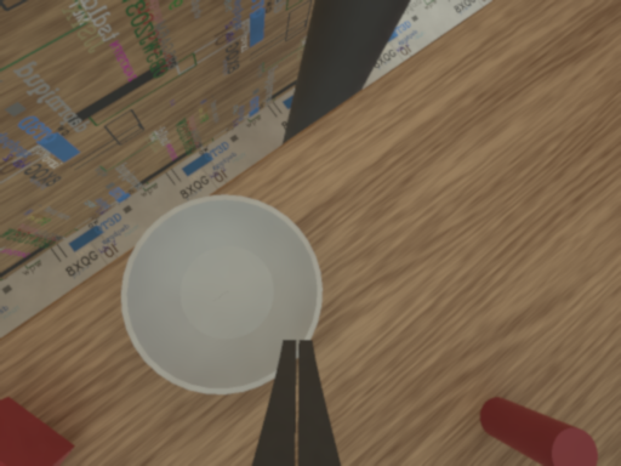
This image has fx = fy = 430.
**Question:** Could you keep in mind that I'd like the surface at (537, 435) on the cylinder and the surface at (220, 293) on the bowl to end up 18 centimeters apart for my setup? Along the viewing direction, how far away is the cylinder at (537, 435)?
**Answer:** 23.6 centimeters

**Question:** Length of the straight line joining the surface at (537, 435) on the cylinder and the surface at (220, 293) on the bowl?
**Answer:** 20 centimeters

